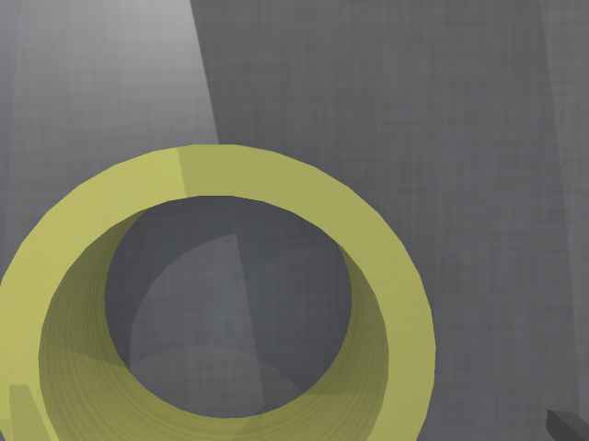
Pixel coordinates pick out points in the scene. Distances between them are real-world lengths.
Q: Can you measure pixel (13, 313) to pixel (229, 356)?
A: 2.8 in
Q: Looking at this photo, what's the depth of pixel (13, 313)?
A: 4.3 in
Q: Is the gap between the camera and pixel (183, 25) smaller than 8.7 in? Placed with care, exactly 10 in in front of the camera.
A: No
